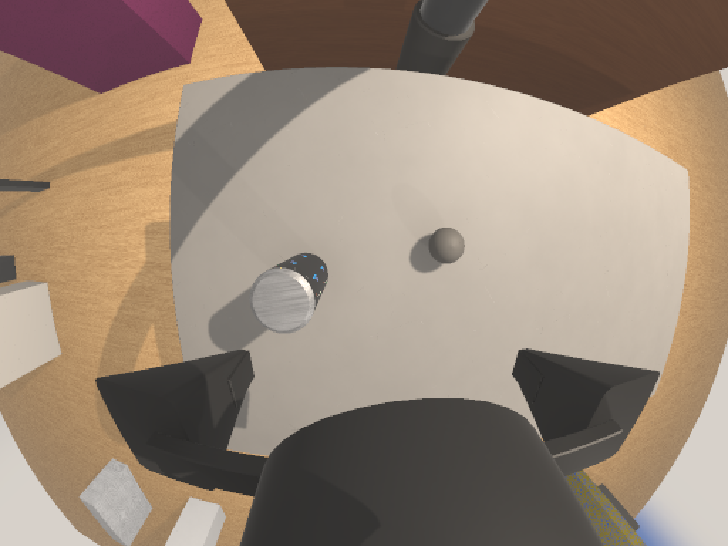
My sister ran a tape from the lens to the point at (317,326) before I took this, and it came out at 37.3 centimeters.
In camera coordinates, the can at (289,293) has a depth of 22.2 centimeters.
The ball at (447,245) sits 31.8 centimeters from the camera.
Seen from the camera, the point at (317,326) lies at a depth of 37.3 centimeters.
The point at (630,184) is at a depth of 35.7 centimeters.
